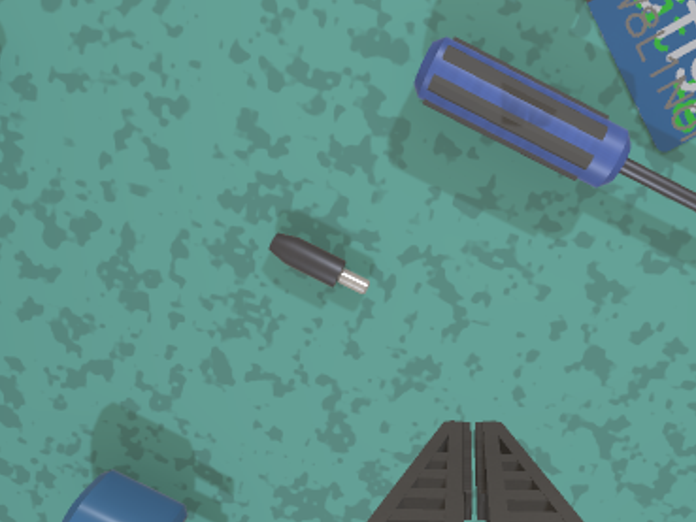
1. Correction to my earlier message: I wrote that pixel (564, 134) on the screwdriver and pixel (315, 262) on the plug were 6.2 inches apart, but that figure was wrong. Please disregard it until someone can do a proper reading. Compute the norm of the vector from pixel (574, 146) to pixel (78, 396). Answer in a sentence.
The segment joining pixel (574, 146) and pixel (78, 396) has a length of 8.3 inches.
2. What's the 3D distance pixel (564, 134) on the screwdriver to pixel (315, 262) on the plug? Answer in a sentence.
Measured point to point, pixel (564, 134) on the screwdriver and pixel (315, 262) on the plug are 3.7 inches apart.
